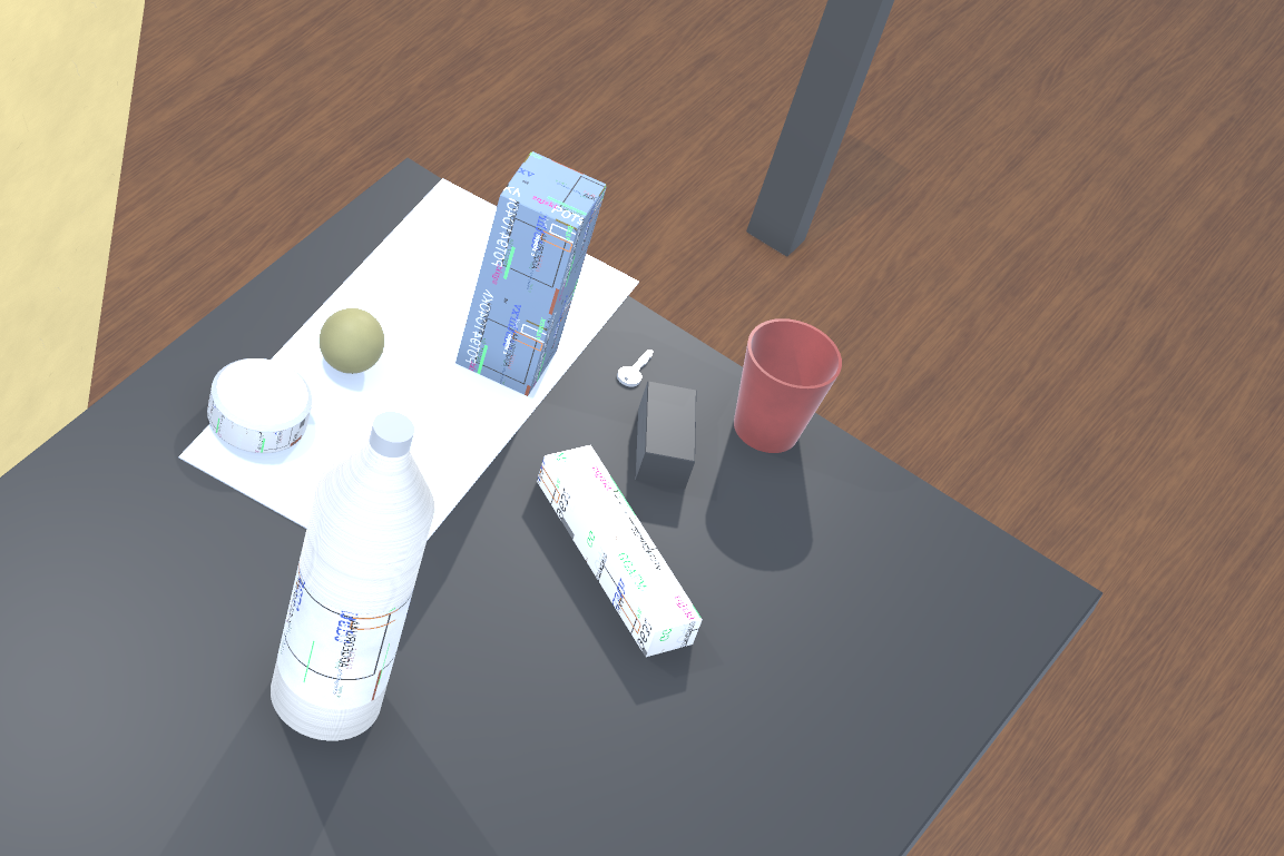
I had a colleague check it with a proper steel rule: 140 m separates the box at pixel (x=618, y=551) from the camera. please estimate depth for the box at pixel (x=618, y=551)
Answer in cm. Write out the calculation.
140 m can't be right, so I'll go by the picture.
Real span ≈ 5.5 cm
Endpoints: (591, 566), (646, 532)
Apparent span = sqrt((646 - 591)^2 + (566 - 532)^2) = 65 px
Focal length ≈ 2930 px
Depth = focal length * real span / apparent span = 2930 * 5.5 / 65 = 247.9 cm
